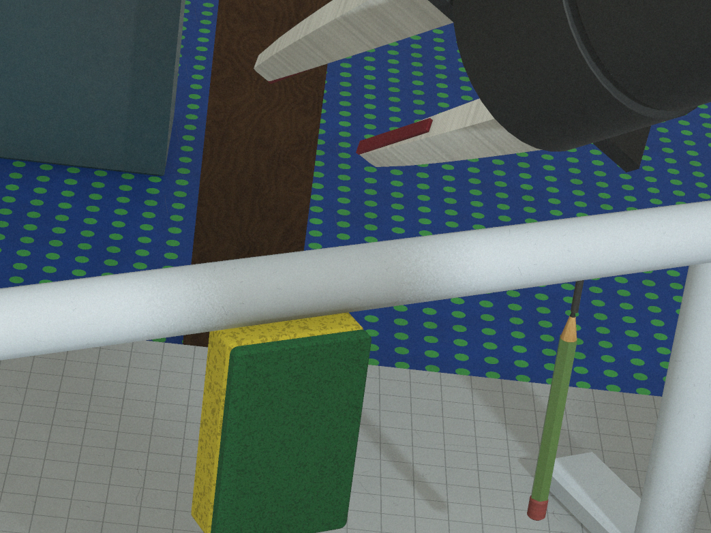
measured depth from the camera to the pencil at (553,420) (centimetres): 104.7
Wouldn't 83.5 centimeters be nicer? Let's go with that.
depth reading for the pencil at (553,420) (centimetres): 104.7
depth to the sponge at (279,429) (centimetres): 95.3
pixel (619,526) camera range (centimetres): 112.8
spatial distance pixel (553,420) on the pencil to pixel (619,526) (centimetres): 10.3
